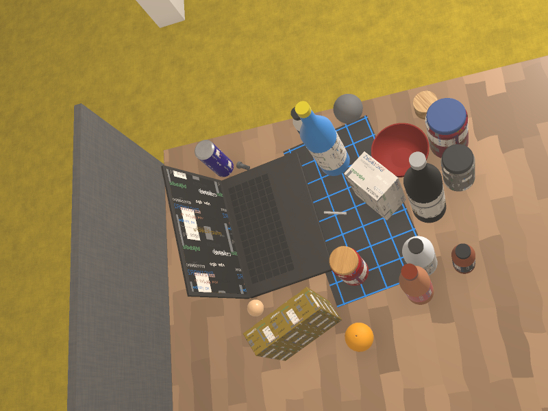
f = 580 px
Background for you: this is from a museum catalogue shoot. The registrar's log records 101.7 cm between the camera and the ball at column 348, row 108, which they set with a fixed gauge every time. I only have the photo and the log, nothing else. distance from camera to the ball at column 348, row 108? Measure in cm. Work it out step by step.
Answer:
Distance from the camera ≈ 101.7 cm, as given
No estimate is needed, so the answer is 101.7 cm.
